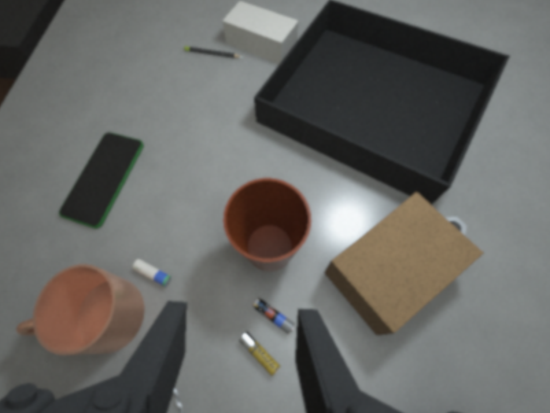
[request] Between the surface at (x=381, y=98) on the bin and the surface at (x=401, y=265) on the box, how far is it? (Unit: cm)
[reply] 27 centimetres
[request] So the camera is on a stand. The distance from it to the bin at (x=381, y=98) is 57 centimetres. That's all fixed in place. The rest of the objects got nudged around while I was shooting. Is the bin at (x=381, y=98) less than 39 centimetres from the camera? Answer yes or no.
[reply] No
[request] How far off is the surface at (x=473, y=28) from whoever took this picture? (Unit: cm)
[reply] 63 centimetres
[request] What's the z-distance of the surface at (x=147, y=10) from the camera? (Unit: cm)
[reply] 66 centimetres
